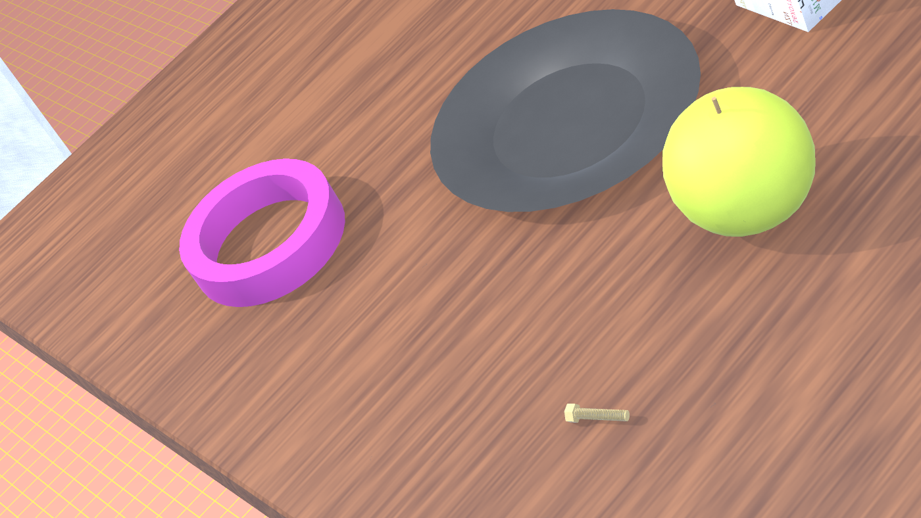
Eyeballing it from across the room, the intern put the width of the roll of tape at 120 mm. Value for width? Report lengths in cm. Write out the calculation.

Distance ≈ 111.0 cm
Opposite edges: (194, 278), (331, 187)
Size in the image = √((331 − 194)² + (278 − 187)²) = 164 px
Focal length ≈ 1790 px
Real size = distance × size in the image / focal length = 111.0 × 164 / 1790 = 10.2 cm
